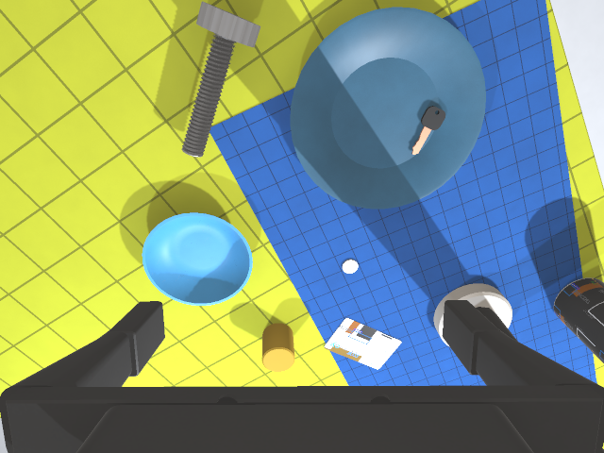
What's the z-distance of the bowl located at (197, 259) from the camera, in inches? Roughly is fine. 17 inches
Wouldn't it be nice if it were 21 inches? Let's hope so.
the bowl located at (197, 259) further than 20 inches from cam no
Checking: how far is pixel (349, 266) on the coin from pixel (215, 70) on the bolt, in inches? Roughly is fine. 10 inches
